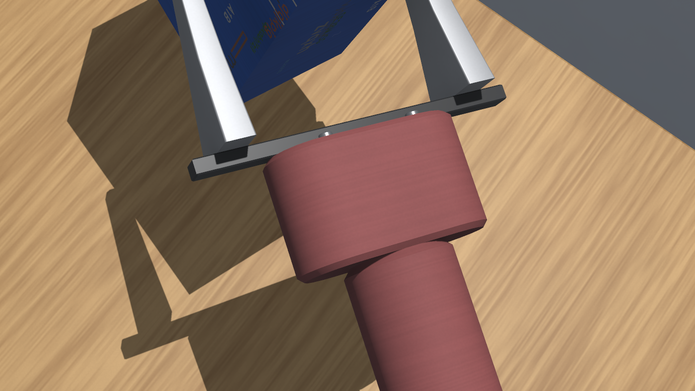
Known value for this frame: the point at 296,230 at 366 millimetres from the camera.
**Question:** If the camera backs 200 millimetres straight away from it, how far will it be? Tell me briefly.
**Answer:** That comes to 566 millimetres.

